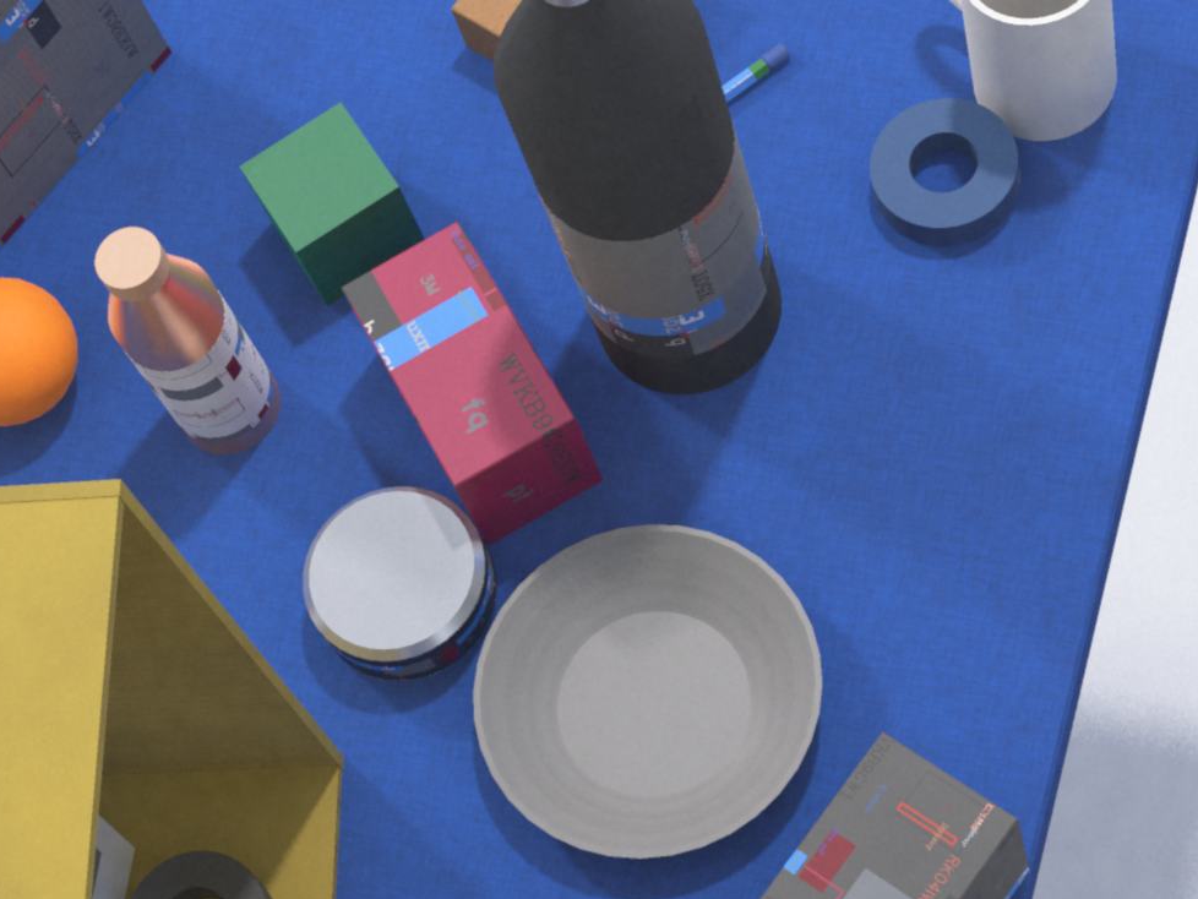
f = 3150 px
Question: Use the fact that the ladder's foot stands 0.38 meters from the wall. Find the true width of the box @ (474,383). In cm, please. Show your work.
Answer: Depth ~ 141.1 cm
Edge pixels: (414, 416), (533, 349)
Span in pixels = sqrt((533 - 414)**2 + (416 - 349)**2) = 137 px
Real span = depth * span in pixels / focal length = 141.1 * 137 / 3150 = 6.1 cm
